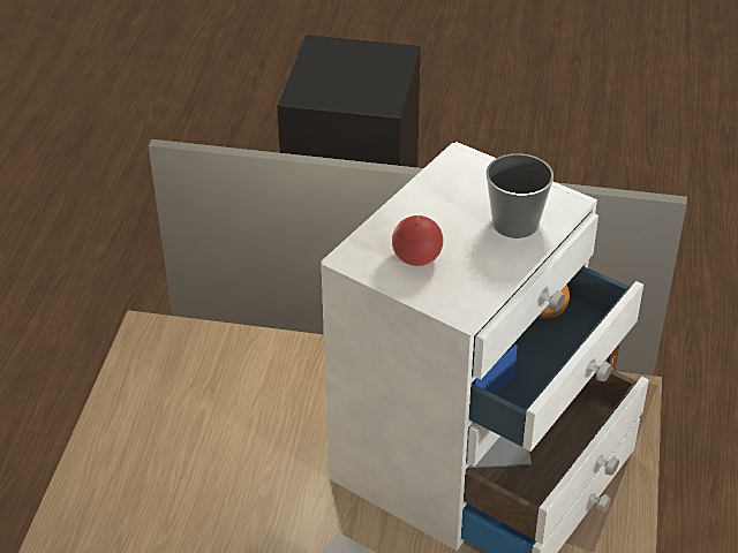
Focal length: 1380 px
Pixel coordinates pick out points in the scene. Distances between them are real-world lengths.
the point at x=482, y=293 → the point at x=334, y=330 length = 0.23 m
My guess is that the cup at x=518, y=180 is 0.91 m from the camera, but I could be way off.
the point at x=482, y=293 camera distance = 1.76 m
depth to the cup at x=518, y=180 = 1.86 m
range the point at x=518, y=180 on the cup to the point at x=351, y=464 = 0.5 m
